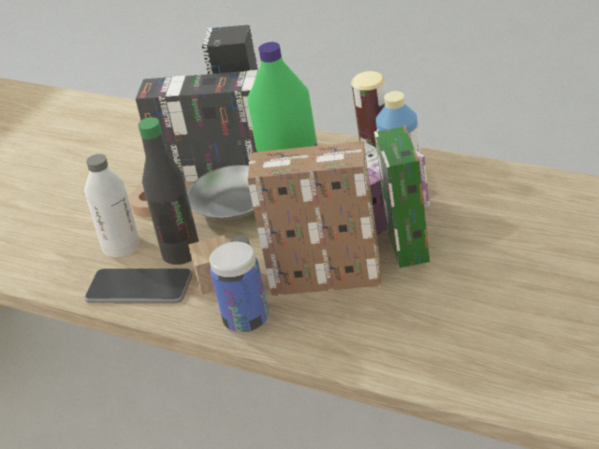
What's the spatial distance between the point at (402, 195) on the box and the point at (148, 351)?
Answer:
109 cm
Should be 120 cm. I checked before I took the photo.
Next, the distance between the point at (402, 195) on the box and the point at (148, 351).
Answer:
120 cm
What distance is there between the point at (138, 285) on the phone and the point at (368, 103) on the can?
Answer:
50 cm
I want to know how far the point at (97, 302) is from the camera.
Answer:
198 cm
